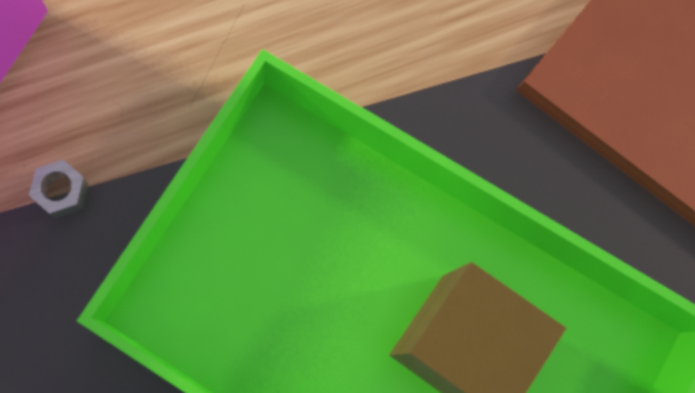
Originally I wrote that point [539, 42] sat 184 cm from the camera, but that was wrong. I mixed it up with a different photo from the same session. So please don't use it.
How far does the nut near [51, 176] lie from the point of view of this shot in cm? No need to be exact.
about 23 cm
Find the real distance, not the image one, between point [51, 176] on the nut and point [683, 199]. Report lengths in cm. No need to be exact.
about 21 cm
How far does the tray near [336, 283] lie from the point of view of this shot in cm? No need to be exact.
about 24 cm
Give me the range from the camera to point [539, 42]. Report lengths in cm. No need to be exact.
about 27 cm
